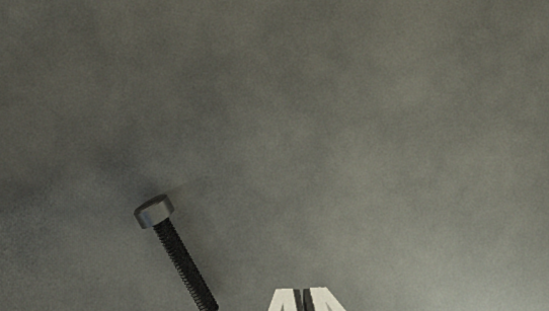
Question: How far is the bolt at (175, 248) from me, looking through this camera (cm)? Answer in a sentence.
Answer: The range from the camera to the bolt at (175, 248) is 16.6 centimetres.

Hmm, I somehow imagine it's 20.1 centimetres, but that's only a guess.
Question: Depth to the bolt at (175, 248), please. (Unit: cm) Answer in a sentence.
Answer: The distance between the lens and the bolt at (175, 248) is 16.6 centimetres.

